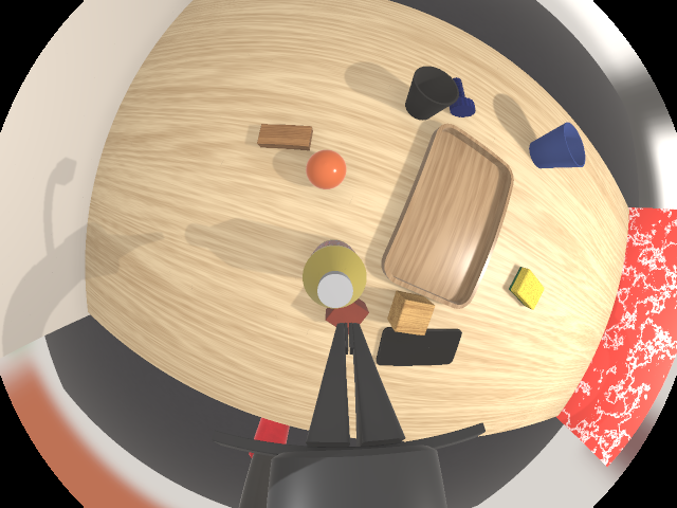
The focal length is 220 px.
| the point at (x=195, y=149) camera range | 31cm |
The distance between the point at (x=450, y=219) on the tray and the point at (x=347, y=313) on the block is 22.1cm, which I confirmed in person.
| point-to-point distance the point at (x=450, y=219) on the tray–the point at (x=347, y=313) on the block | 22.1cm |
